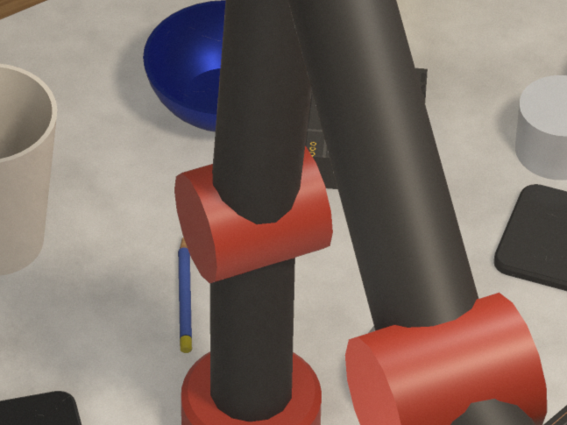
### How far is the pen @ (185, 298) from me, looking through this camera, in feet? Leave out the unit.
6

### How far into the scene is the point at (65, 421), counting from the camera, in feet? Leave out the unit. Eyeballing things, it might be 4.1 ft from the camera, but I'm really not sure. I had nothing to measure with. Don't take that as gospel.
5.8

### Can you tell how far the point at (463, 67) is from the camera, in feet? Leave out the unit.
6.5

